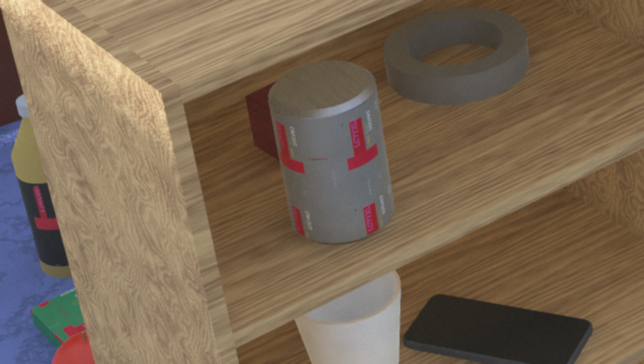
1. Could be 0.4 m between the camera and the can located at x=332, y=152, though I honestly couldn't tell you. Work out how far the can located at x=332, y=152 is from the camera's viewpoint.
around 1.31 m
